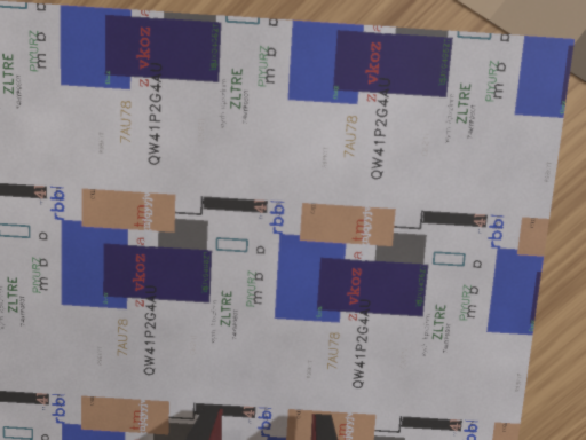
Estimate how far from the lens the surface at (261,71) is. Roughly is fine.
Roughly 0.15m.

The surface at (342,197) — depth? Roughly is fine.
Roughly 0.16m.

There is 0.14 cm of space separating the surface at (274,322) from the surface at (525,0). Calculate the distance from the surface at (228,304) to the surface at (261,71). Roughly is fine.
Roughly 0.09m.

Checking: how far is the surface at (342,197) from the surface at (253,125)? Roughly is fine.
Roughly 0.04m.

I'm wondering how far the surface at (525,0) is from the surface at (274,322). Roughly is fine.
About 0.14m, going by the photo. Is 0.14 cm a typo?

